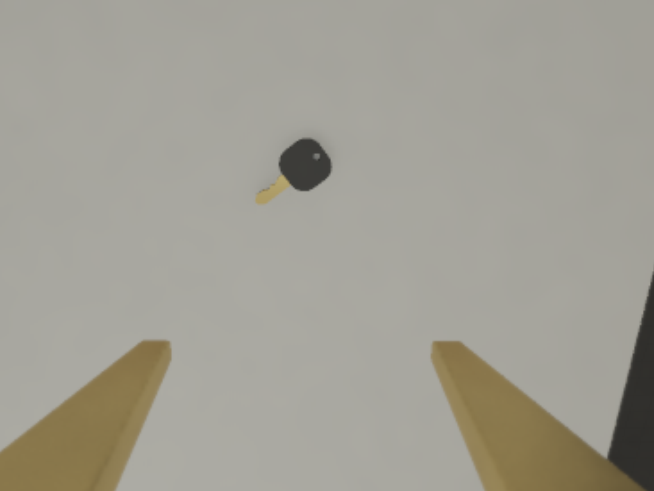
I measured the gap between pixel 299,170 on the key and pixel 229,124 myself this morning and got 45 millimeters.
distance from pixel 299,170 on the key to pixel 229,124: 45 millimeters
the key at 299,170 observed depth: 279 millimeters
